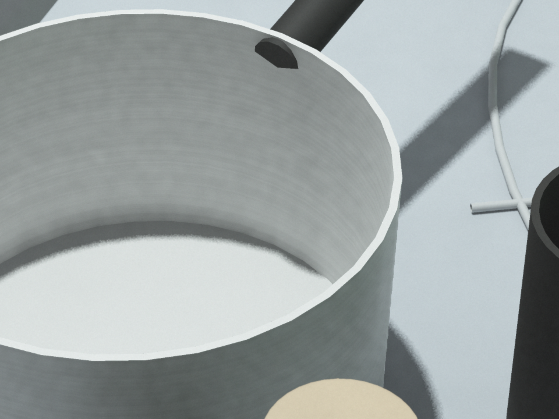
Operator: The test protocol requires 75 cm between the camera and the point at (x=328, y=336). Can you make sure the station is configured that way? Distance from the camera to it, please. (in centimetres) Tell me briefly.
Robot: The point at (x=328, y=336) is at a depth of 65.3 cm.
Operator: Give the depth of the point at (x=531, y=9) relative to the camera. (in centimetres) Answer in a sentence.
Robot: The z-distance from the camera to the point at (x=531, y=9) is 96.4 cm.
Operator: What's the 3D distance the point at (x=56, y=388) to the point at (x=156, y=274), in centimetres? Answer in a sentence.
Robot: The vector from the point at (x=56, y=388) to the point at (x=156, y=274) has a length of 18.4 cm.
